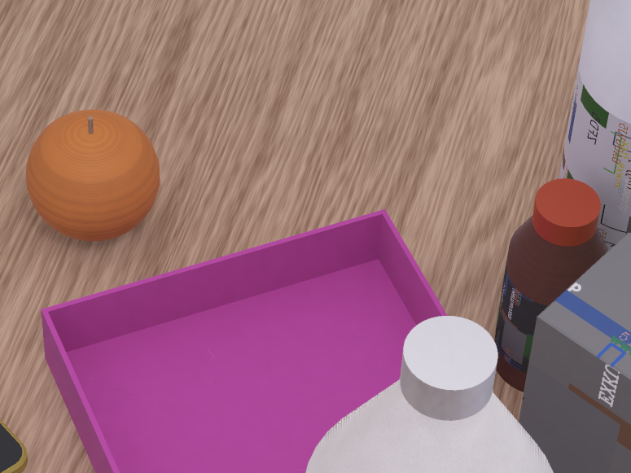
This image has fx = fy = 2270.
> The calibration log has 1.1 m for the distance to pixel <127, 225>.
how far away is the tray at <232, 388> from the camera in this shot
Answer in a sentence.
The depth is 1.062 m.
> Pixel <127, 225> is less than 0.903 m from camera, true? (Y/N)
N
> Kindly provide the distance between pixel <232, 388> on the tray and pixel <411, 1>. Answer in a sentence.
I get 0.288 m.
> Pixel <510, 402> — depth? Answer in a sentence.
It's 1.067 m away.
